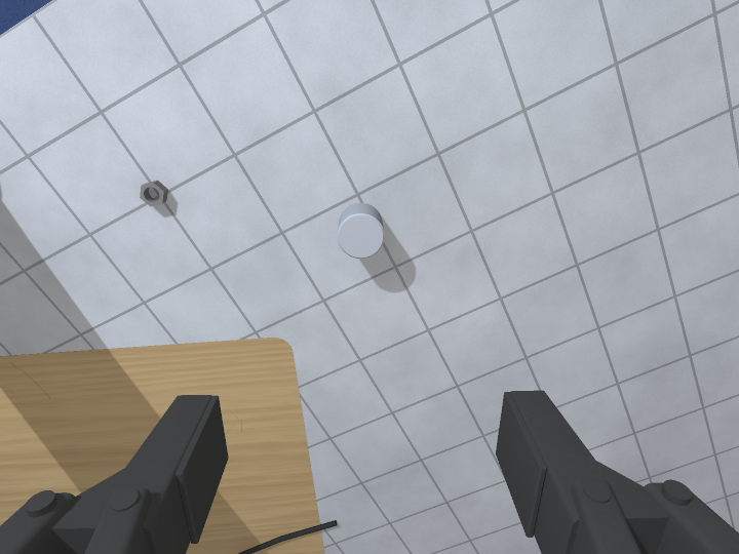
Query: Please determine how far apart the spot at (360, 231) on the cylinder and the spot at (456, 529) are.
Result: 28.8 centimeters.
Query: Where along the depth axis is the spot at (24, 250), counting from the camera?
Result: 27.7 centimeters.
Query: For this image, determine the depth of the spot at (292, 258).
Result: 28.2 centimeters.
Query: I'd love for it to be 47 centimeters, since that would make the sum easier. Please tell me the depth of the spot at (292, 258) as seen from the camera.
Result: 28.2 centimeters.
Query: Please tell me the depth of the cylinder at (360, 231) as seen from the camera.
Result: 25 centimeters.
